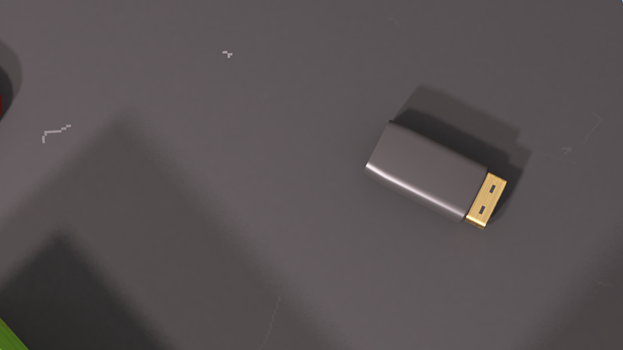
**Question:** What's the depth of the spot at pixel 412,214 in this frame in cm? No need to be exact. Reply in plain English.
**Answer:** About 44 centimeters from the camera.

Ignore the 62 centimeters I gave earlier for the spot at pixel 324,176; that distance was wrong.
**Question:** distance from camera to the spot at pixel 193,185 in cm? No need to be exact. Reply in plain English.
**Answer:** About 44 centimeters from the camera.

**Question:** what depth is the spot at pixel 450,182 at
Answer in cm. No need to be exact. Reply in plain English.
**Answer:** The depth is 43 centimeters.

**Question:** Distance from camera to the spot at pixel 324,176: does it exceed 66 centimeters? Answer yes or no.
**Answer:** no

